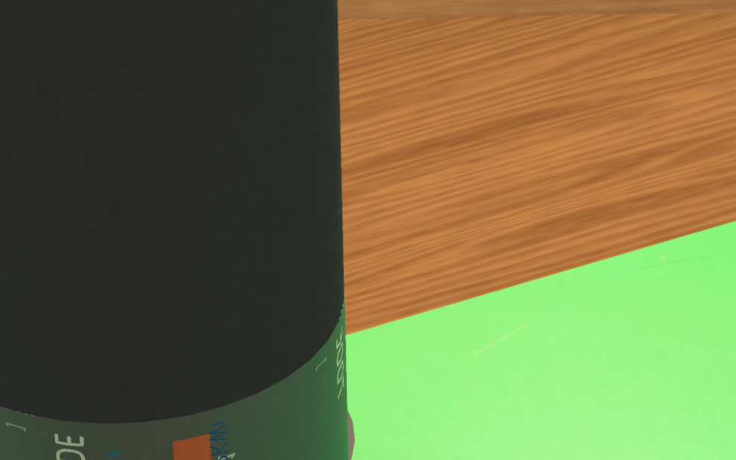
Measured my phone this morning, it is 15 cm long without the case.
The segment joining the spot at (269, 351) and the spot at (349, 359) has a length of 29 cm.
